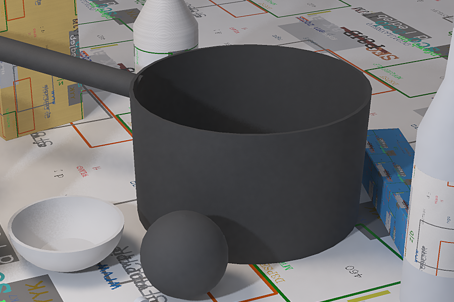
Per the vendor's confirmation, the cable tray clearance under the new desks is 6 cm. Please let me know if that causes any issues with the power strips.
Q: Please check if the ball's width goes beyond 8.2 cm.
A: No.
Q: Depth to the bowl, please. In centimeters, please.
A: 84.8
